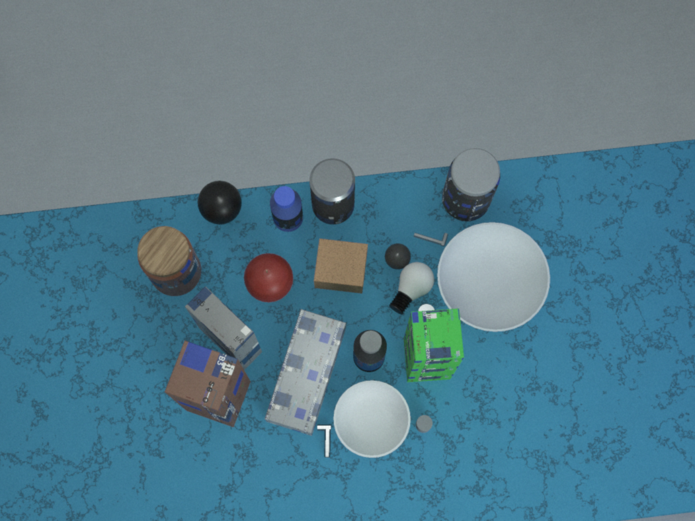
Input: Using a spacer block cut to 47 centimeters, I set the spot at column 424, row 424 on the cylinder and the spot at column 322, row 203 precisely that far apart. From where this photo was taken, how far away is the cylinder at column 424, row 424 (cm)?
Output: 208
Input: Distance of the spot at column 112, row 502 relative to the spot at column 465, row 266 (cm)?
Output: 84
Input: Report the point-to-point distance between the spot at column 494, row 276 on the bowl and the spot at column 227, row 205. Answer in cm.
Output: 56
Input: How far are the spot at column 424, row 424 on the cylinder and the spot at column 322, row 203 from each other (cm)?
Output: 47
